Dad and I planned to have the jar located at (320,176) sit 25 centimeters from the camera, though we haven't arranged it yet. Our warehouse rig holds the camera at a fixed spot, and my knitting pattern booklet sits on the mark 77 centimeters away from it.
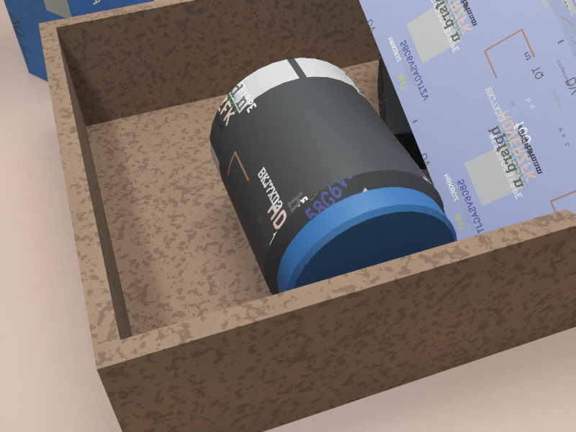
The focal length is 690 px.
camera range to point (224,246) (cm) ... 37.3
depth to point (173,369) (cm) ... 24.8
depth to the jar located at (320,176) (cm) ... 28.3
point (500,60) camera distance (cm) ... 29.3
